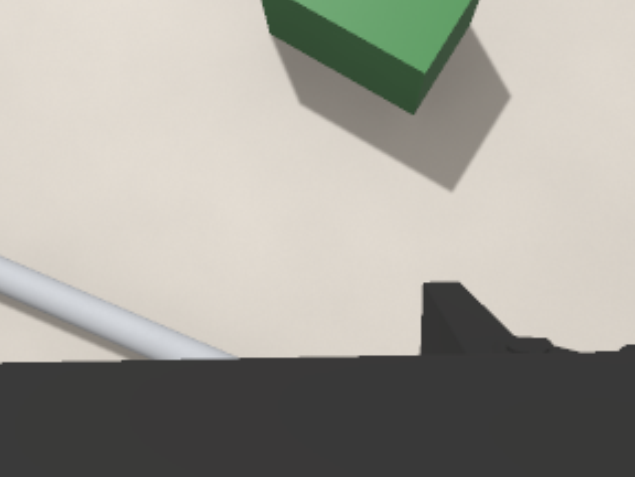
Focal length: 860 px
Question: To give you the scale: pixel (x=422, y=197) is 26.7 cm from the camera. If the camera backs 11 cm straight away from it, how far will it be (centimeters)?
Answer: 37.7 cm.

